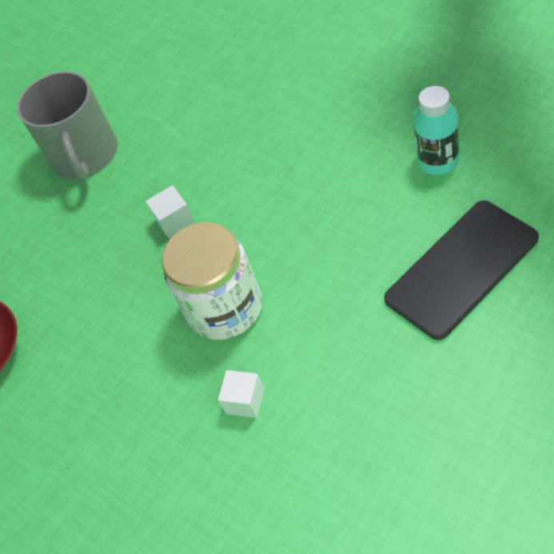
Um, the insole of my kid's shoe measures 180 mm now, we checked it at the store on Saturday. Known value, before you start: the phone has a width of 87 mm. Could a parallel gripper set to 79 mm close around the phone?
No.
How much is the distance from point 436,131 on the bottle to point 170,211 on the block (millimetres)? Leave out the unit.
333
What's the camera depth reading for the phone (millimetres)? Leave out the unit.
977
